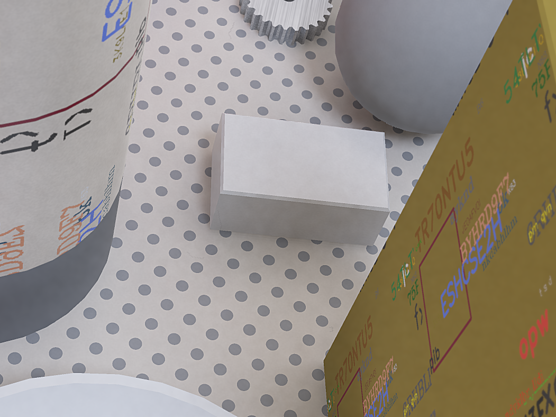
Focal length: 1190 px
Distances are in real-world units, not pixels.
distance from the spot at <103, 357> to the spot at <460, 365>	13.9 centimetres
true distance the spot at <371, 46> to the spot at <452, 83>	2.9 centimetres
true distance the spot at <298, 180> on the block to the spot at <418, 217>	9.7 centimetres
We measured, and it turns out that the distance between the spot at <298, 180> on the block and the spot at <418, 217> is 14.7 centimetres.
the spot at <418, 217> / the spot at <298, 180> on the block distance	14.7 centimetres
